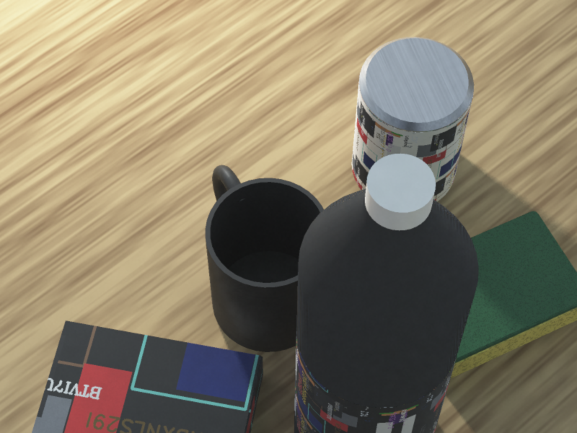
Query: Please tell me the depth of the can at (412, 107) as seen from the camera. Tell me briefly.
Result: The depth is 83.7 centimetres.
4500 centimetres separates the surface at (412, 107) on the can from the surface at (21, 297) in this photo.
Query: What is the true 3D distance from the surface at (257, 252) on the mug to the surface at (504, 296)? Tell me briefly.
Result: About 17.1 centimetres apart.
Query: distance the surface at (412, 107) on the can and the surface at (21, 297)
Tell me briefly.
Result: I think there's been a mix-up: it looks like 29.2 centimetres, not 4500 centimetres.
